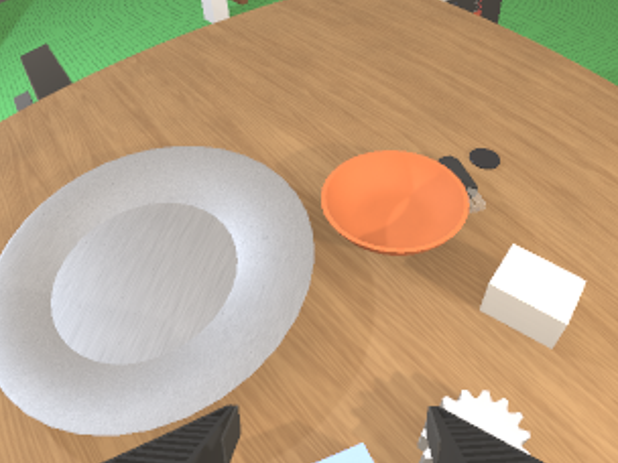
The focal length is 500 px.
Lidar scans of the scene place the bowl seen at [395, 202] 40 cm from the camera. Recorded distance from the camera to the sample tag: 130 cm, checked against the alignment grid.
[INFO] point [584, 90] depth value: 53 cm
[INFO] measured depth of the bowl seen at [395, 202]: 40 cm
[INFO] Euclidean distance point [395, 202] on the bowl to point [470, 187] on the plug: 6 cm
